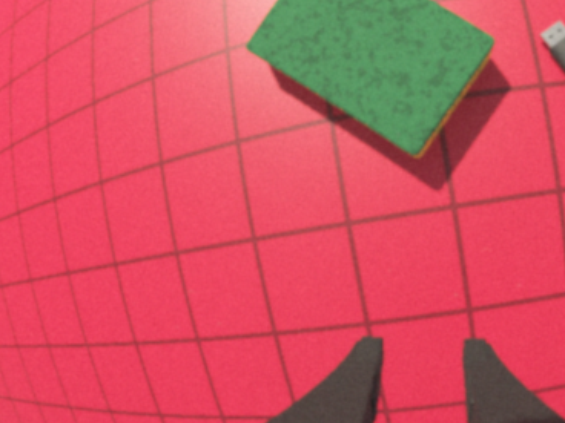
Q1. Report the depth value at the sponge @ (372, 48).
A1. 18.7 cm

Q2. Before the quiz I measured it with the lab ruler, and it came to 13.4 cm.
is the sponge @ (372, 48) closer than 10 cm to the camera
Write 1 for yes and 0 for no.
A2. 0

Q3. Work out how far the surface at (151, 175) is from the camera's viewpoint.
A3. 19.3 cm

